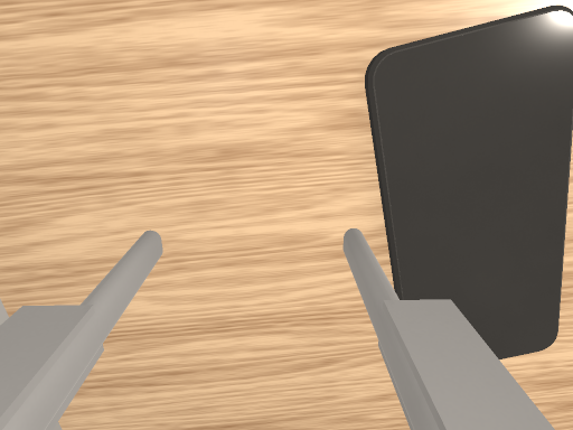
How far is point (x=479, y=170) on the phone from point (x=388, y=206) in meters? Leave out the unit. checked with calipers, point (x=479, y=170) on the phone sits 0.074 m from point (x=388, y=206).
0.074
